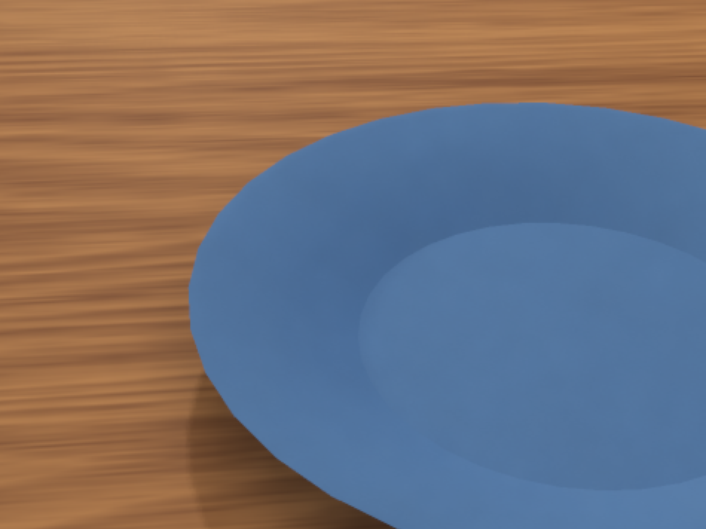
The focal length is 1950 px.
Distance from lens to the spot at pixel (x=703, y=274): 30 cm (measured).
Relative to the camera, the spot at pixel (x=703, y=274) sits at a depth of 30 cm.
